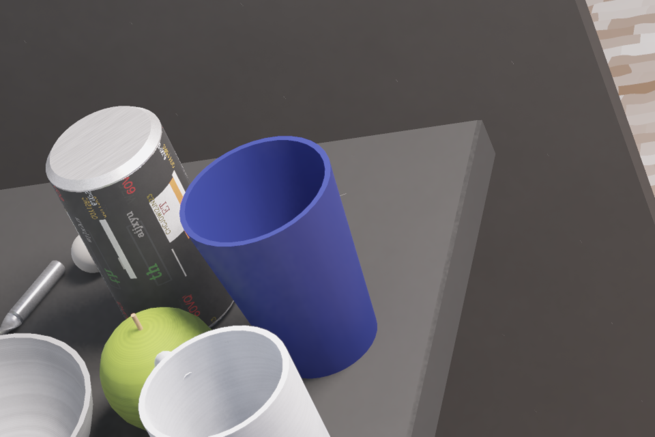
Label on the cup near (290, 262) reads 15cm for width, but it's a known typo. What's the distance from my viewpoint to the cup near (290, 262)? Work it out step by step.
True size: about 7.1 cm
Endpoints: (232, 298), (346, 217)
Size in the image = sqrt((346 - 232)^2 + (298 - 217)^2) = 140 px
Focal length: about 2490 px
Distance from the camera = focal length * true size / size in the image = 2490 * 7.1 / 140 = 126.3 cm
